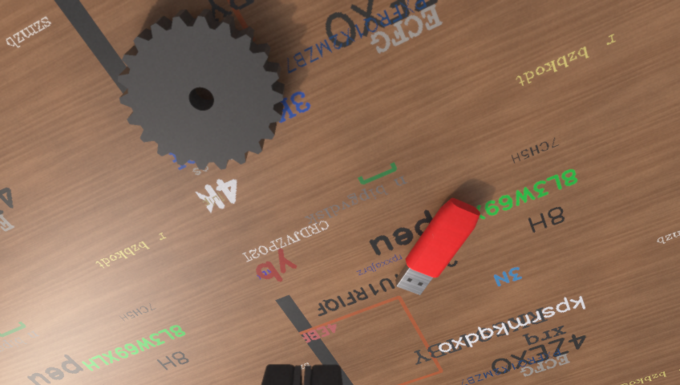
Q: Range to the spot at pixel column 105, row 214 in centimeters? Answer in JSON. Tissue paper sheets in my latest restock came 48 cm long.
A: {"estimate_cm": 21.5}
